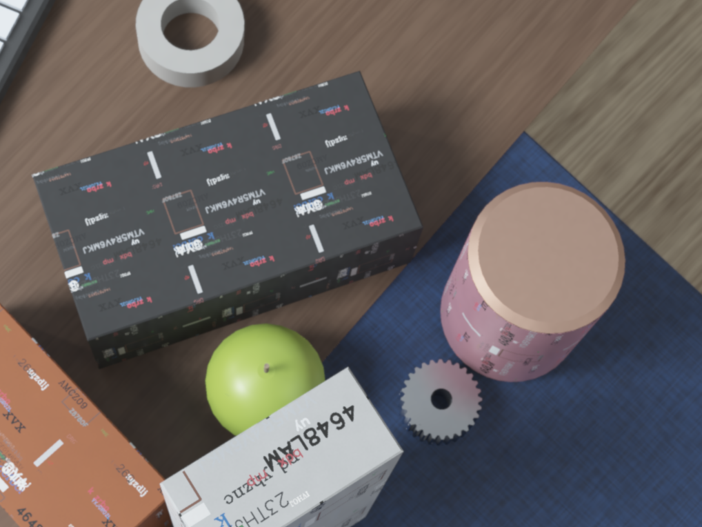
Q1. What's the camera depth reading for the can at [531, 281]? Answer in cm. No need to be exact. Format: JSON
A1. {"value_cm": 70}

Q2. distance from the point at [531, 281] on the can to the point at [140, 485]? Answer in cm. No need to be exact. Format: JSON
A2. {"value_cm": 20}

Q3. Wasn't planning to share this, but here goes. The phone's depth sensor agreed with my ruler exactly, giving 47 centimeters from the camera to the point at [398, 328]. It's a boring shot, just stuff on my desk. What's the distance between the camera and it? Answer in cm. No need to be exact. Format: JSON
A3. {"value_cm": 47}

